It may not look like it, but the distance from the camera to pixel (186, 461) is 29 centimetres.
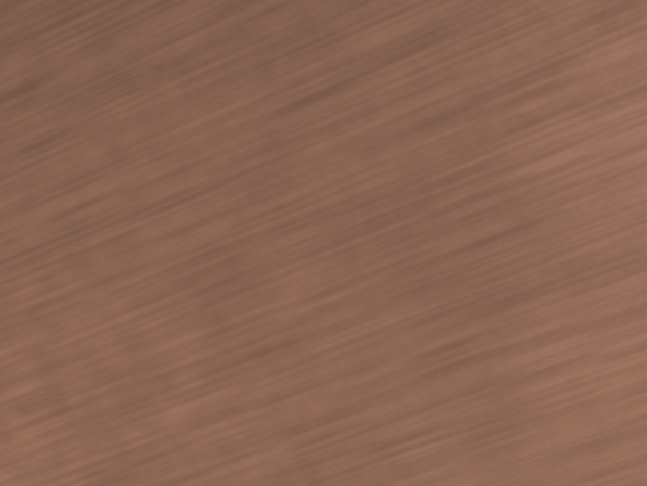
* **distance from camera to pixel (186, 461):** 29 centimetres
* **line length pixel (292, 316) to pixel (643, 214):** 7 centimetres
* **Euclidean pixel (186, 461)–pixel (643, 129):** 12 centimetres
